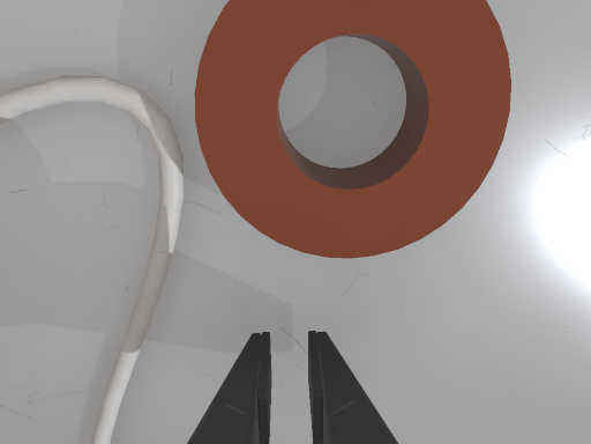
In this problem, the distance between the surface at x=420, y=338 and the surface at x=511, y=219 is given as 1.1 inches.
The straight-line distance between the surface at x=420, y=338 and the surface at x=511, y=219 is 1.1 inches.
